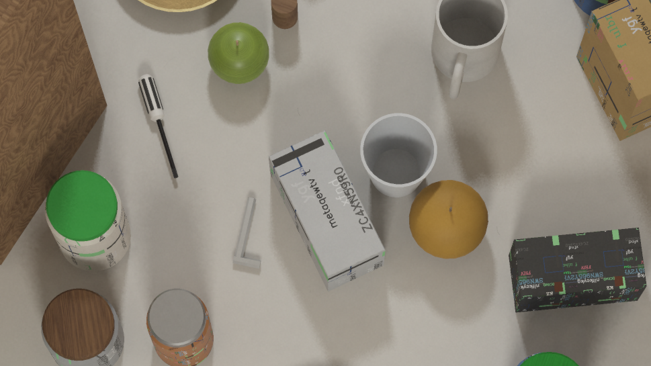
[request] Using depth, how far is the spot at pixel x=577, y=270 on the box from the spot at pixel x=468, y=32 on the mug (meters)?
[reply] 0.3 meters
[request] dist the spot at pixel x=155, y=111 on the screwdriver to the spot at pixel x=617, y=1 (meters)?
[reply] 0.49 meters
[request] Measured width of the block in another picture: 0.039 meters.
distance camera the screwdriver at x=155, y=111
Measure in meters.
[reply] 2.44 meters
